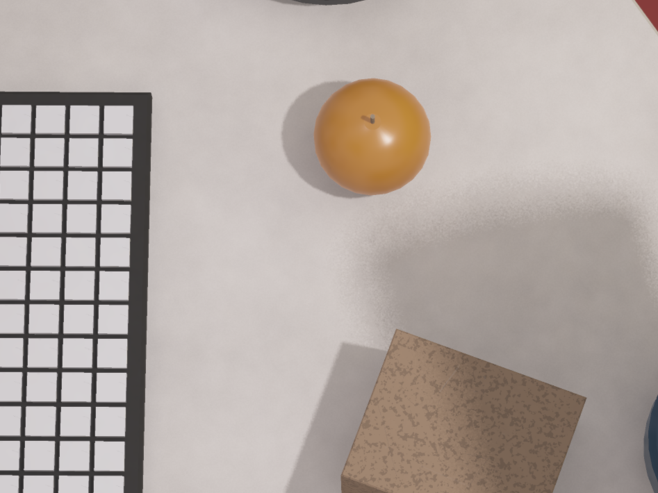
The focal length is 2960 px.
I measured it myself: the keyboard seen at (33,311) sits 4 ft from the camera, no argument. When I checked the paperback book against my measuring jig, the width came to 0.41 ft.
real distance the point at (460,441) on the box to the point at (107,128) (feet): 0.7
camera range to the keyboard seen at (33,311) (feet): 4
